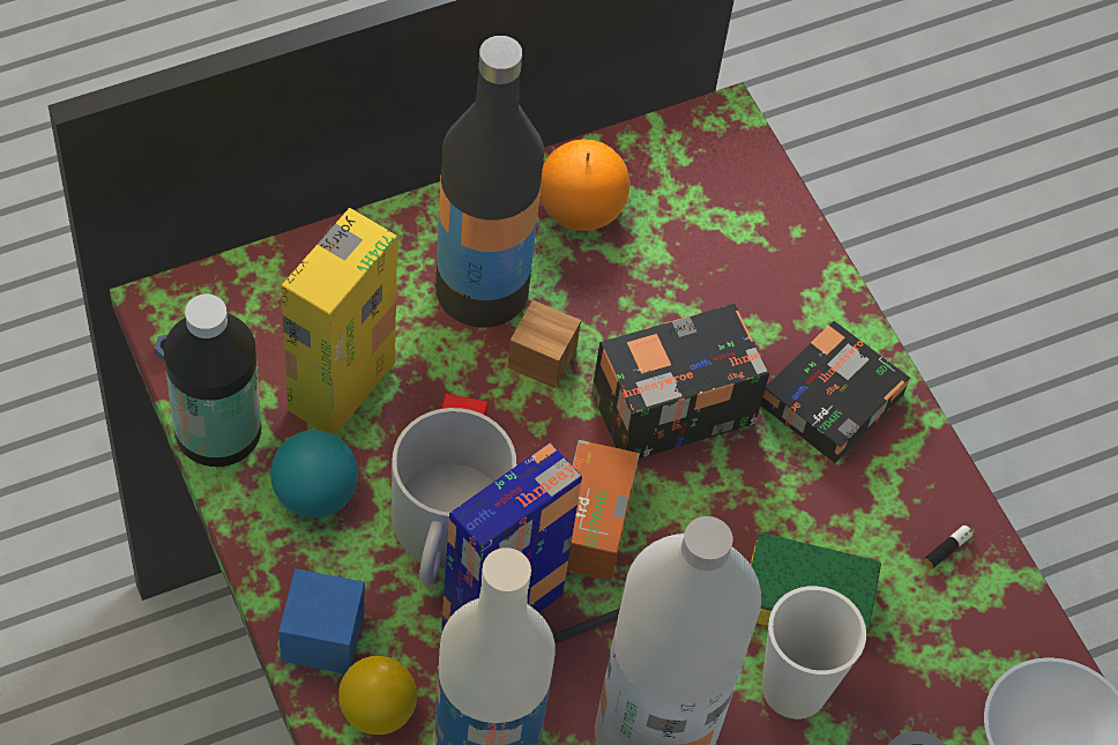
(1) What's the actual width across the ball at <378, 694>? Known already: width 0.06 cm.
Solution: Roughly 0.06 metres. The 0.06 cm figure must have the wrong number or unit.
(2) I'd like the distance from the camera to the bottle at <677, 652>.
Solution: 1.51 metres
